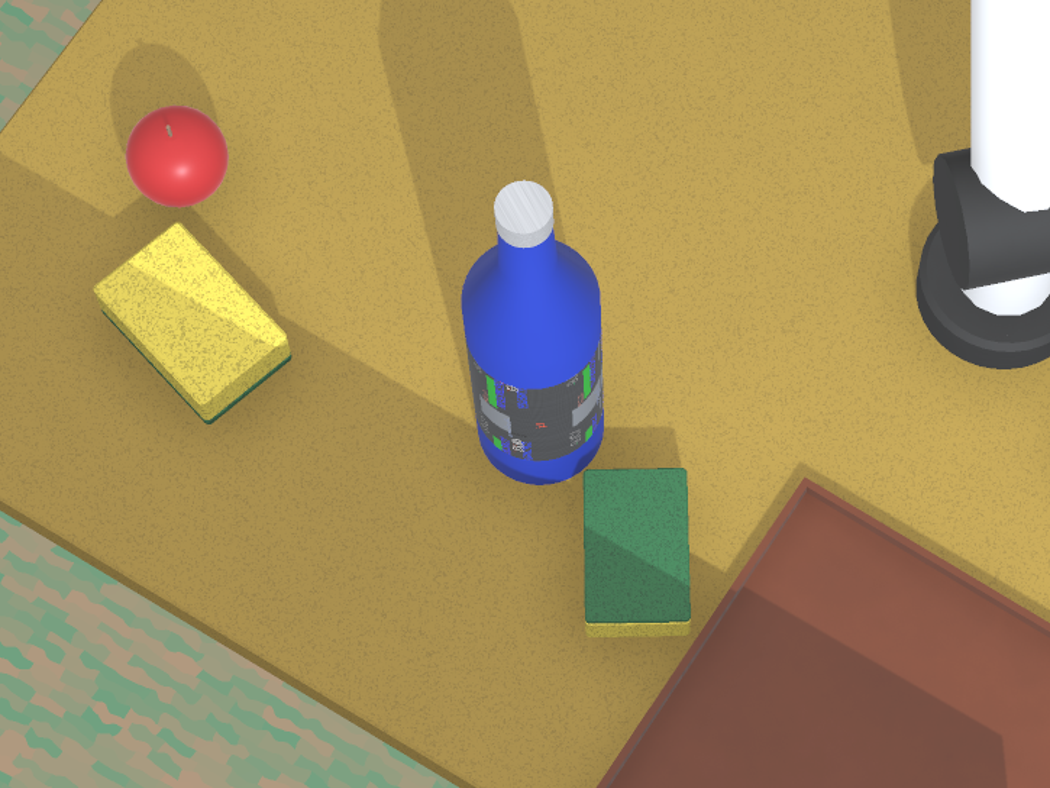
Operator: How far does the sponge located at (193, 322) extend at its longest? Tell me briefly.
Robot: I'd say 0.11 m.
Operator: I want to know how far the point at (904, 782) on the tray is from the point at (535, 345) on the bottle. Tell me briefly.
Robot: That's roughly 0.34 m.
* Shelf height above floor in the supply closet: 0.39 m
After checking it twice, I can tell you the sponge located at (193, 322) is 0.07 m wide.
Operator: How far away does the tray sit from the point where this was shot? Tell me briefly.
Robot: It's 1.76 m away.
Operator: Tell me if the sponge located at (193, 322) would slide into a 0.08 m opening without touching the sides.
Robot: yes
